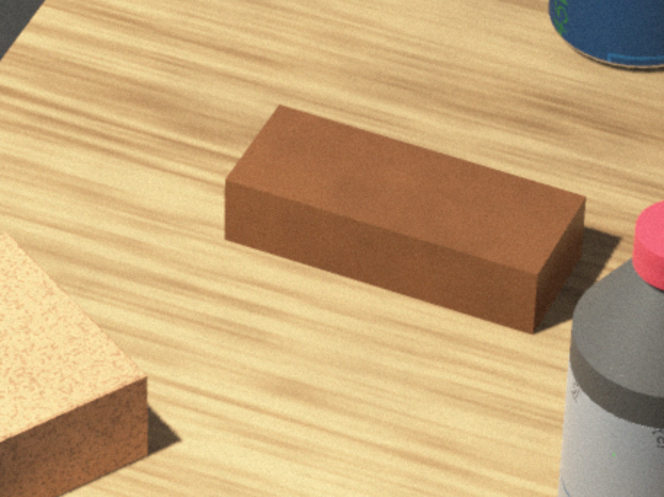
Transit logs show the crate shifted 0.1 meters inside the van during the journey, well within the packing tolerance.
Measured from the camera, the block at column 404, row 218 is 1.58 meters away.
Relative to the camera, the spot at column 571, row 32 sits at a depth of 1.69 meters.
